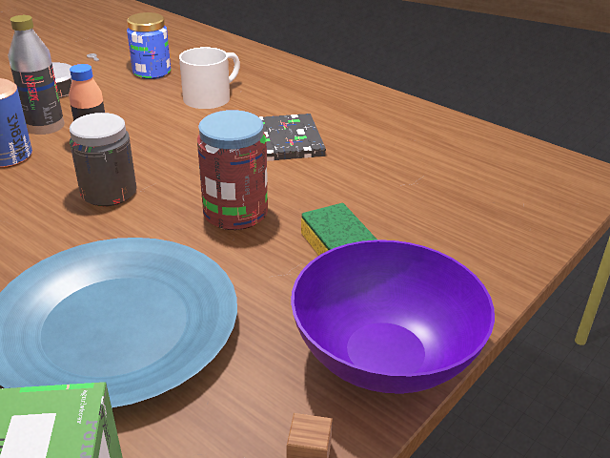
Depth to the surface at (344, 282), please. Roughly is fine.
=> 75cm
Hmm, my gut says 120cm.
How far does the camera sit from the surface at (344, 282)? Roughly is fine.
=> 75cm
